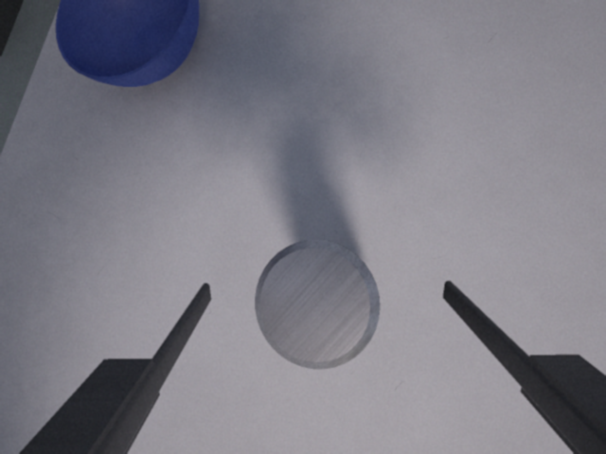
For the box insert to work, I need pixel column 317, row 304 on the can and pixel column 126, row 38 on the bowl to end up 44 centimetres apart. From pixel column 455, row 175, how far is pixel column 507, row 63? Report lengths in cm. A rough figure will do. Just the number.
11

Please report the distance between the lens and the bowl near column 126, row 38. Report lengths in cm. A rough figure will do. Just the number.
32

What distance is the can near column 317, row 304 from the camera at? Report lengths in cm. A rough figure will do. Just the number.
11

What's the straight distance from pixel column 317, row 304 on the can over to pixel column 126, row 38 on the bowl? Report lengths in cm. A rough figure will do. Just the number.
38

